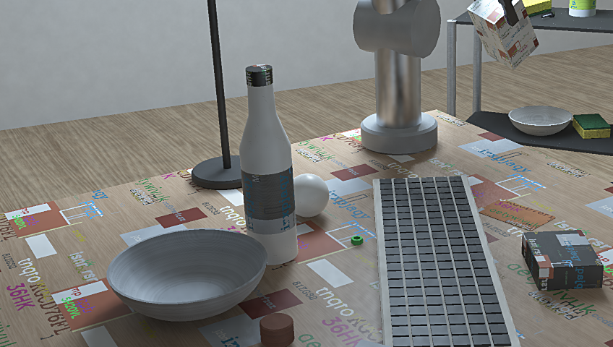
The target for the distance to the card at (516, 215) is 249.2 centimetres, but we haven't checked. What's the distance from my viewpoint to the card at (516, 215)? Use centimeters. That's 115.4 centimetres.
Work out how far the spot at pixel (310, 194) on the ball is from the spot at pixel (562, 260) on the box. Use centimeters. 32.8 centimetres
